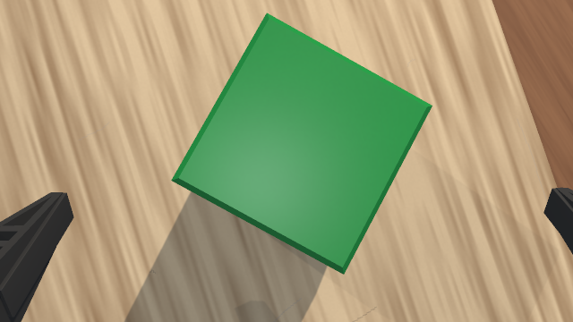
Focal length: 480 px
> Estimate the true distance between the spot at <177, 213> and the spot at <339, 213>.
5.7 cm.
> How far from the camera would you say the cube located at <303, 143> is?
9.9 cm.
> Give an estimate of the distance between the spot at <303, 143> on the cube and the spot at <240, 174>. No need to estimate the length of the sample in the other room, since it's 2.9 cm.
1.5 cm.
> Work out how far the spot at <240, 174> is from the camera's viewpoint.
9.8 cm.
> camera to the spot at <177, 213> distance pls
13.7 cm.
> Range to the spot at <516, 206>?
14.4 cm.
